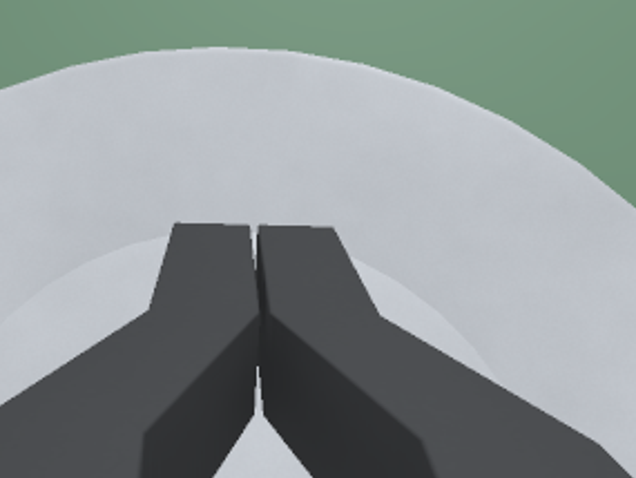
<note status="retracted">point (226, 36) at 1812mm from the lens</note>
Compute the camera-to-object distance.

Maybe 313mm.

